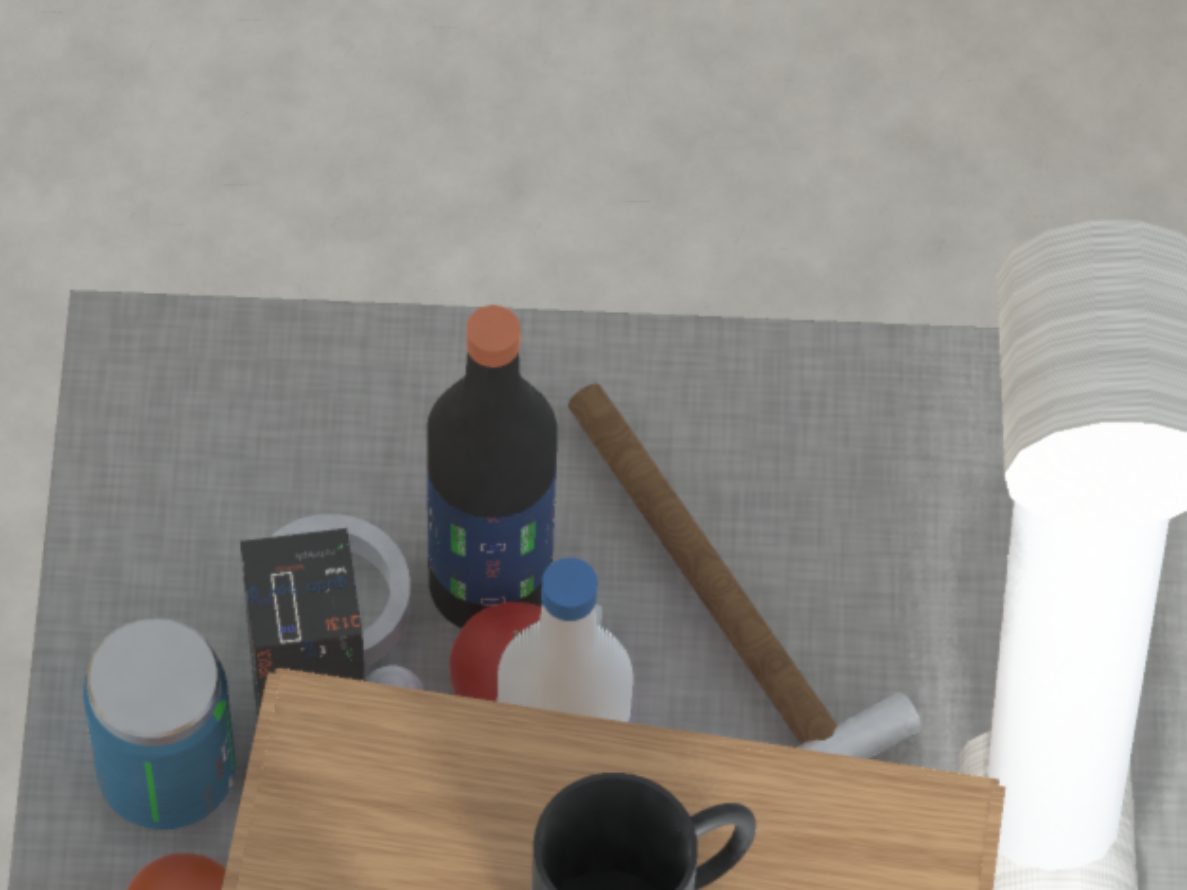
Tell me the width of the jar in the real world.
0.08 m
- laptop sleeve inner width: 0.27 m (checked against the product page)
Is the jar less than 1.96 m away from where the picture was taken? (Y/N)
N
